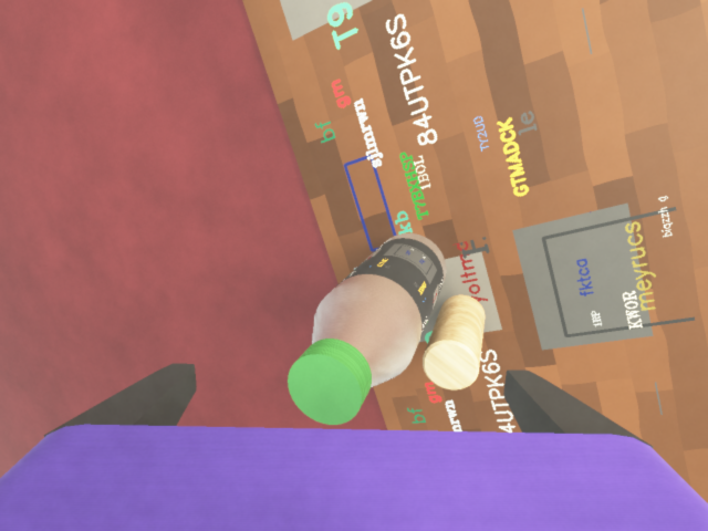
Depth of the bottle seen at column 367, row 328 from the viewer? The camera sees the bottle seen at column 367, row 328 at a depth of 17.5 centimeters.
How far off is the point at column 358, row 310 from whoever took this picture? The point at column 358, row 310 sits 18 centimeters from the camera.
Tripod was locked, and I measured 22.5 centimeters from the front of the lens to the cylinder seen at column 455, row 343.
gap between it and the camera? Relative to the camera, the cylinder seen at column 455, row 343 sits at a depth of 22.5 centimeters.
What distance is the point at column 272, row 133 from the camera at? Along the camera's viewing axis, the point at column 272, row 133 is 30.5 centimeters out.
